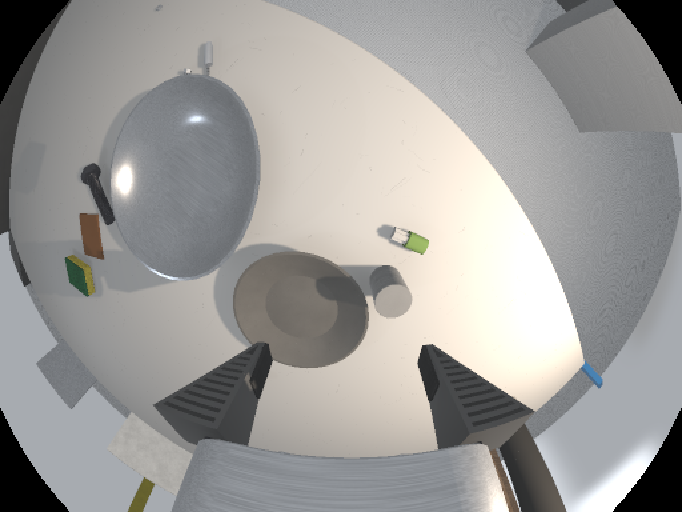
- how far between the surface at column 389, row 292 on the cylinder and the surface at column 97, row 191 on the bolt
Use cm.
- About 40.4 centimetres
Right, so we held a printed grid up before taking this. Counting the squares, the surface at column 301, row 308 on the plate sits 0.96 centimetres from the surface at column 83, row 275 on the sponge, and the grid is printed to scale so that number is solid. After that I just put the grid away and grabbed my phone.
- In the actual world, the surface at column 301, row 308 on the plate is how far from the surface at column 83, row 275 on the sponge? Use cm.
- 0.96 centimetres can't be right. It looks like about 42.1 centimetres.
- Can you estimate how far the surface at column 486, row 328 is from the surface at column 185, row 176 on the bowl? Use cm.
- About 41.6 centimetres
